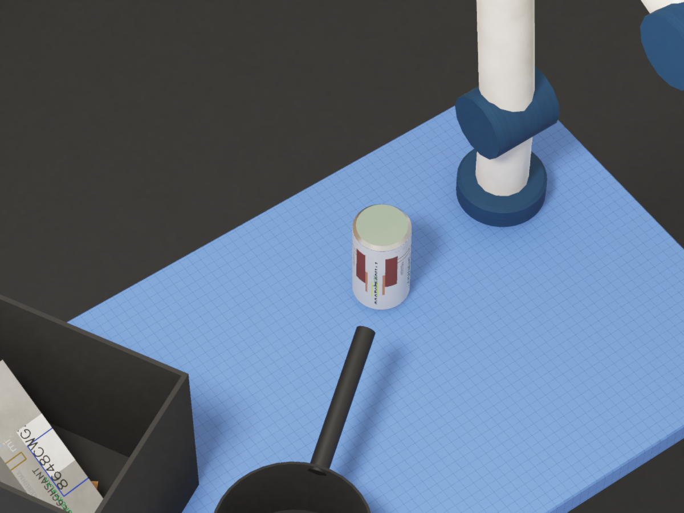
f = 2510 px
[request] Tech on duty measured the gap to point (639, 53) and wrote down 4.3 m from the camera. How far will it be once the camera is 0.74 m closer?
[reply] It works out to 3.56 m.
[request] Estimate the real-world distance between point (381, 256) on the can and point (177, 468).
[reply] A straight line from point (381, 256) on the can to point (177, 468) would be 0.34 m long.
